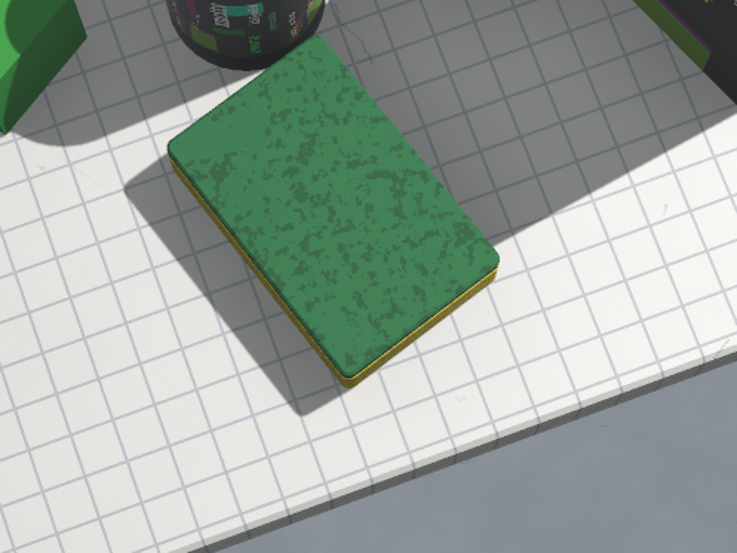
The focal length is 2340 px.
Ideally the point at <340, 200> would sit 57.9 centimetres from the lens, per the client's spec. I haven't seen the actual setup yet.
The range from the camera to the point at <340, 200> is 79.4 centimetres.
